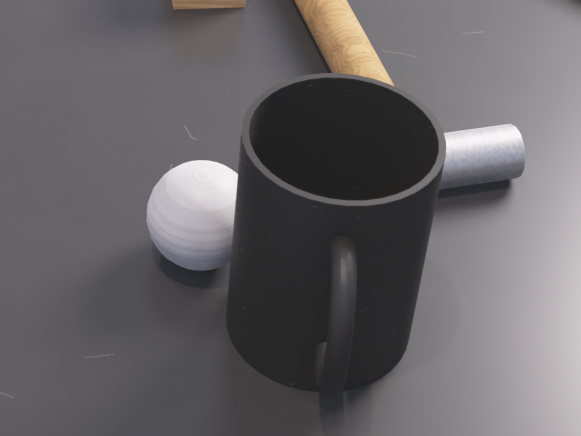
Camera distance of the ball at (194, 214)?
about 684 mm
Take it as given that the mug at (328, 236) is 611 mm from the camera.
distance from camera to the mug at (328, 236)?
611 mm
